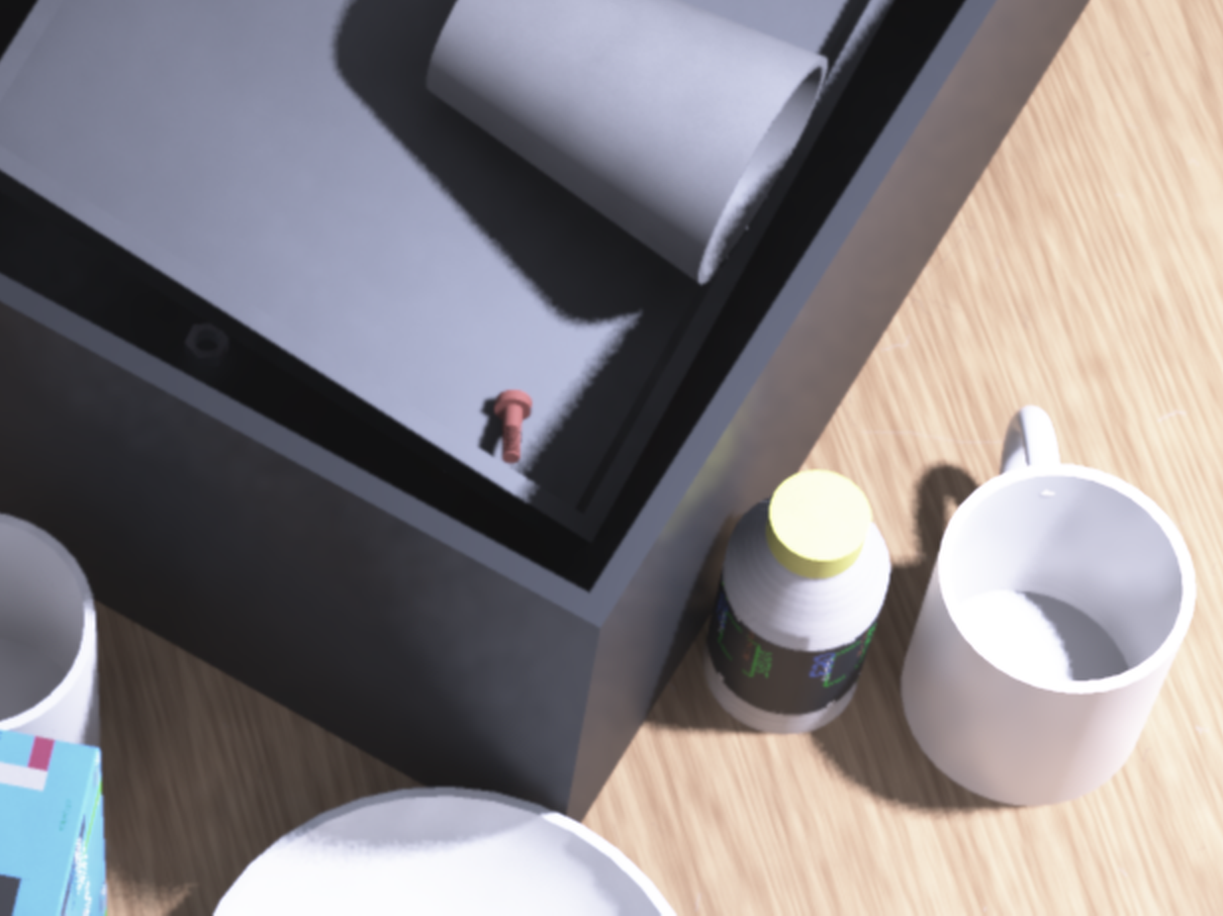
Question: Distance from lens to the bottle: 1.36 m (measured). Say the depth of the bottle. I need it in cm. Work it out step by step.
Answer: Distance from the camera ≈ 136.0 cm (your figure)
So the depth is 136.0 cm.
